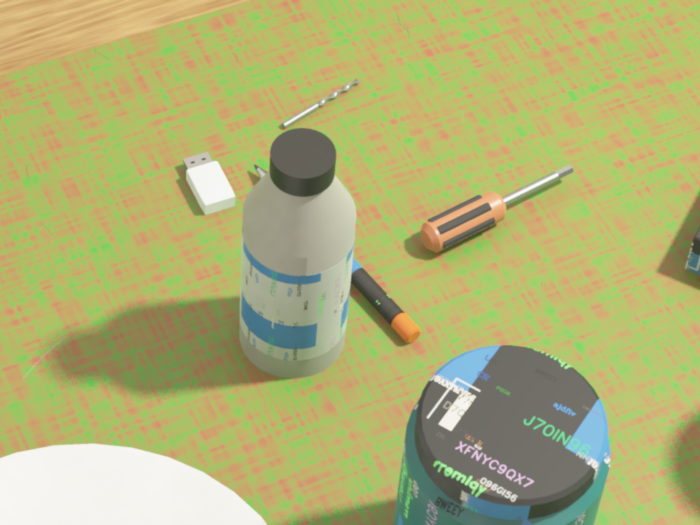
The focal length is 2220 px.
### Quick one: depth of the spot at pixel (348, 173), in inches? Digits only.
46.4

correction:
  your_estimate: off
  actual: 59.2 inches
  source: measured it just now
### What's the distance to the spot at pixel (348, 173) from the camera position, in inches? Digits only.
59.2

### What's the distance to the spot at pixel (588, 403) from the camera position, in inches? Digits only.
47.6

